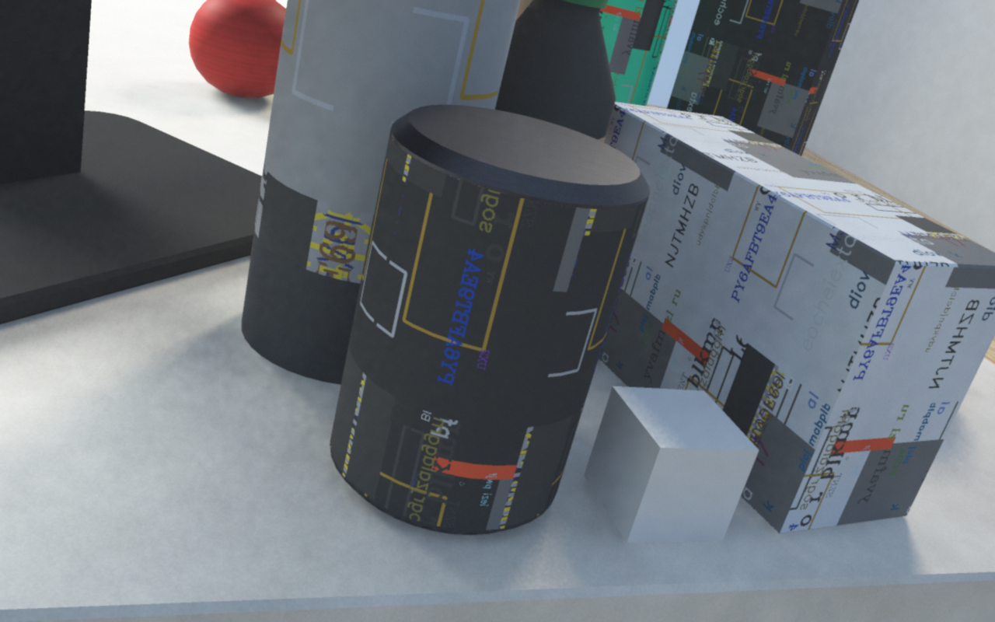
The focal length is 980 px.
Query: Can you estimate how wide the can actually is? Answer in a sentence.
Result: It measures about 7 cm.
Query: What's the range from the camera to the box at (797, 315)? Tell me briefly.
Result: 32.1 cm.
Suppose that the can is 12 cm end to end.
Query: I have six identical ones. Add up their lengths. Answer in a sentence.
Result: That comes to 72 cm.
